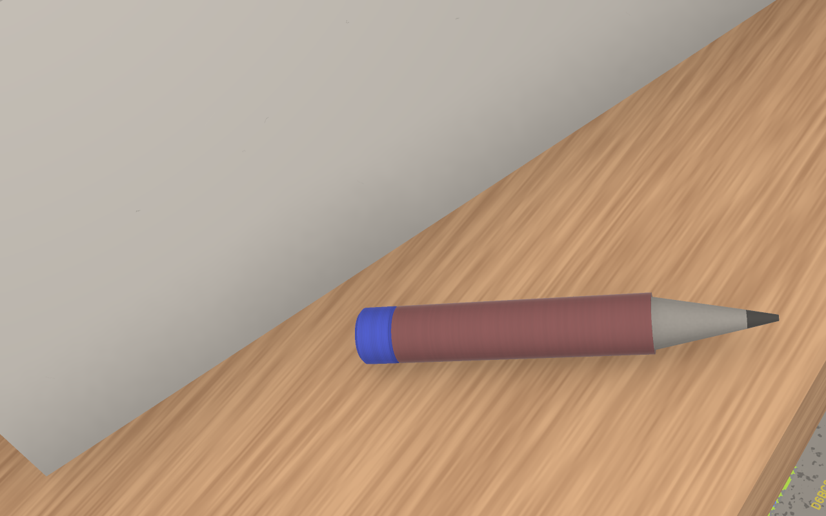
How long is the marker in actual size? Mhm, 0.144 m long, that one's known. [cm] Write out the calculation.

Real size = 14.4 cm, as given
Answer: 14.4 cm
